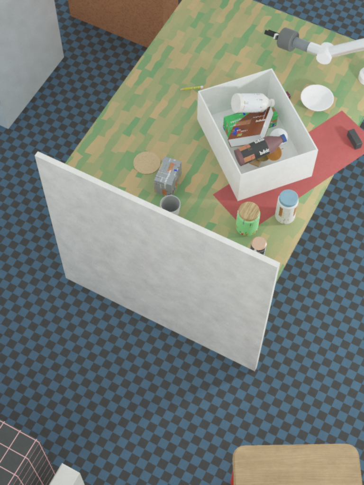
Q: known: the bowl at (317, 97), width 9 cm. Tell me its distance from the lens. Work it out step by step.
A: Physical size ~ 9.0 cm (as stated)
Edge pixels: (301, 98), (333, 98)
Apparent size = 333 - 301 = 32 px
Focal length ~ 870 px
Distance from the camera = focal length * physical size / apparent size = 870 * 9.0 / 32 = 244.7 cm
